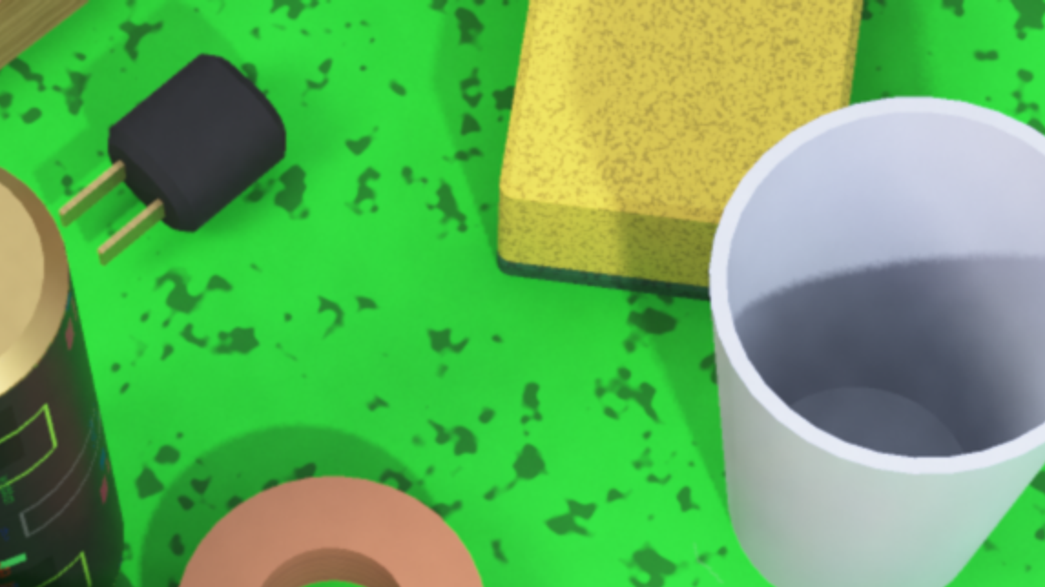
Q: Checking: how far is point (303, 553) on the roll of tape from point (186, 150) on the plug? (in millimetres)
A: 94 mm
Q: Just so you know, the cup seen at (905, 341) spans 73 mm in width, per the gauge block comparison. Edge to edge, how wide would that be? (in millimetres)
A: 73 mm
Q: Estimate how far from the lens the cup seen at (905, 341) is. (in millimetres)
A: 731 mm
